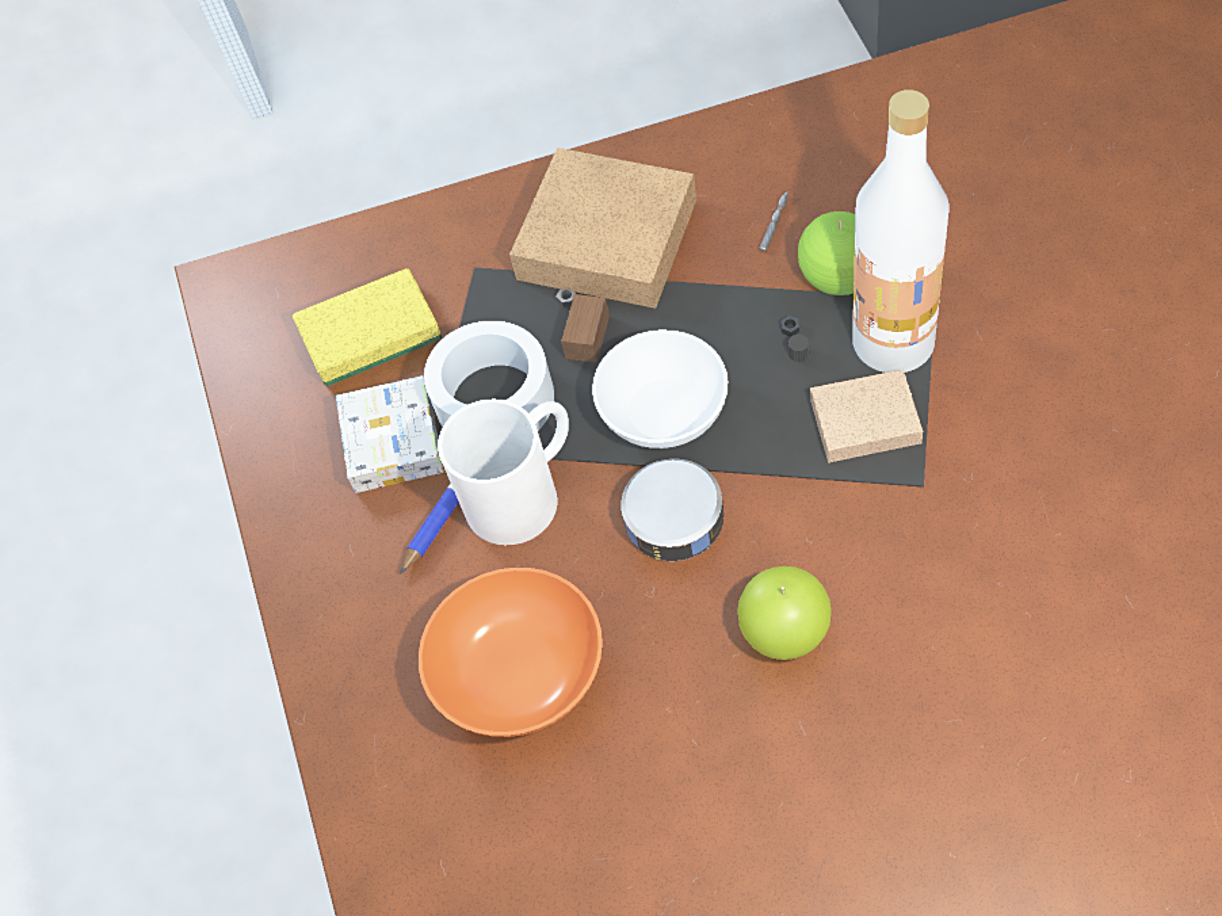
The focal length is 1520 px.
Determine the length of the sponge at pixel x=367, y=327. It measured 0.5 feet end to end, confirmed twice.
0.5 feet
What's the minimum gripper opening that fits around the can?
0.4 feet
